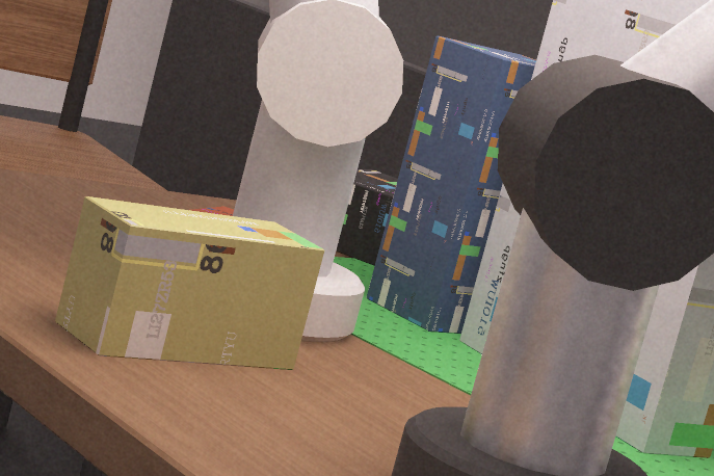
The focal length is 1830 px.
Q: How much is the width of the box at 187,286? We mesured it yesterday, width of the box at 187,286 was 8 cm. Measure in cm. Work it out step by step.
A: Actual size ≈ 8.0 cm (as stated)
So the width is 8.0 cm.
